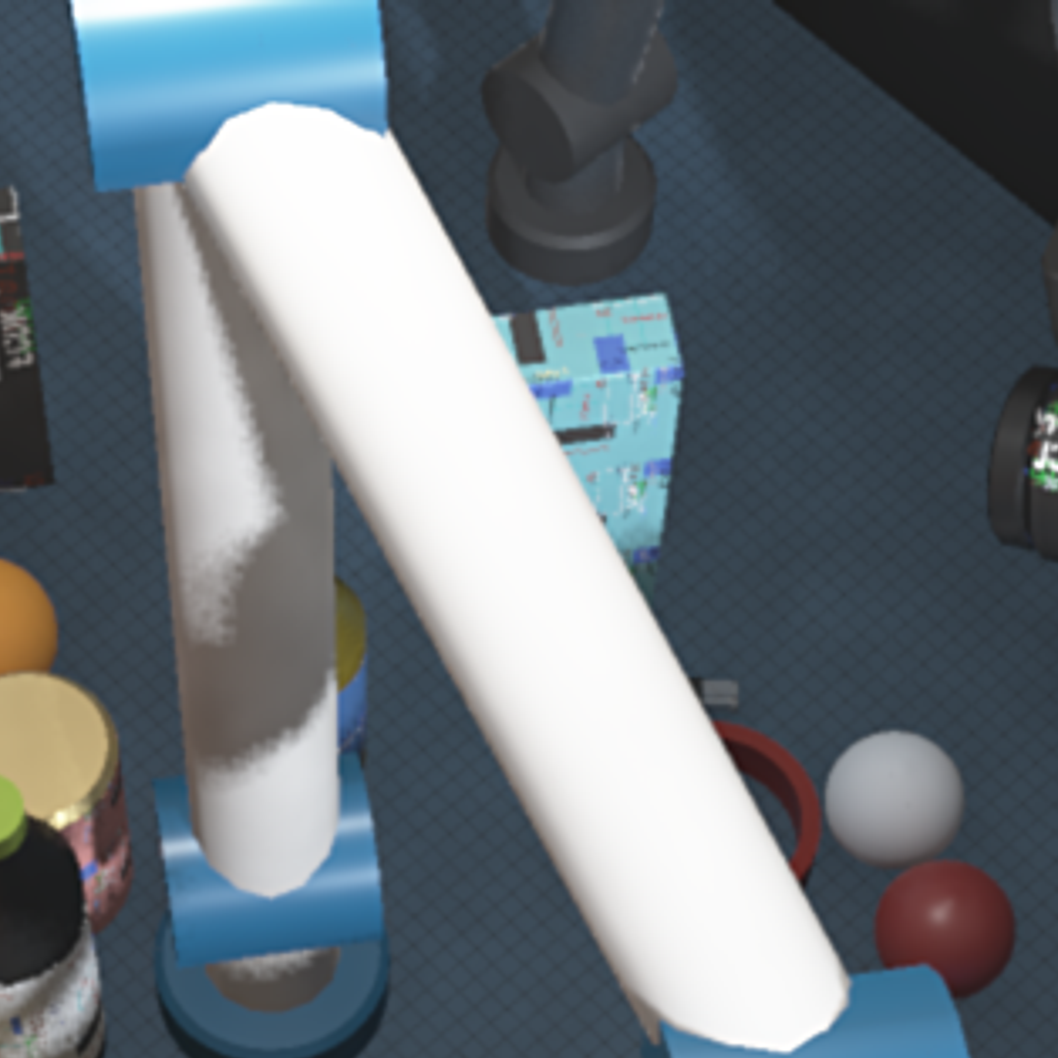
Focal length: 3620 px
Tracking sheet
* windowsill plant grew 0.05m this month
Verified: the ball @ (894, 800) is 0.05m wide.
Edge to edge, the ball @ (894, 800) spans 0.05m.
